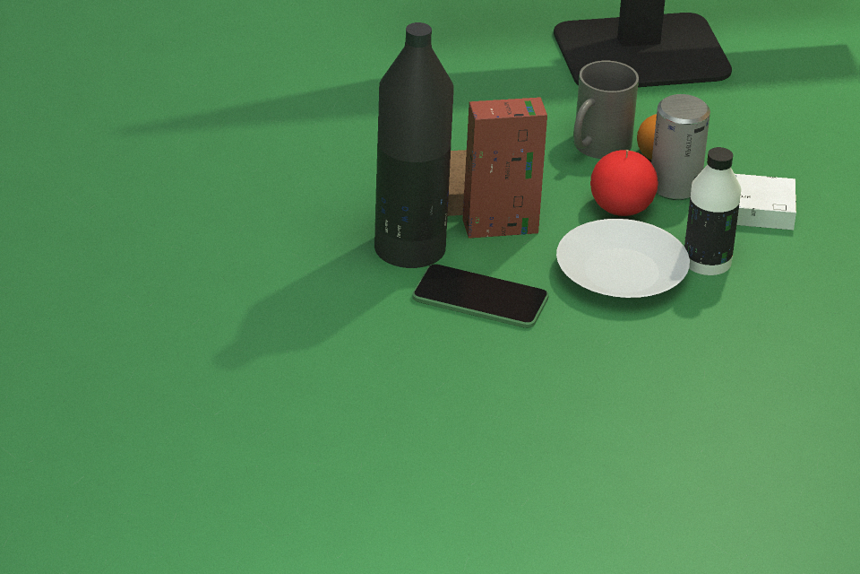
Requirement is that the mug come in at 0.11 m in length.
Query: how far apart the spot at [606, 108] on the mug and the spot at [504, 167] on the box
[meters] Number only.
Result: 0.23
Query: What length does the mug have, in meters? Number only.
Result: 0.13
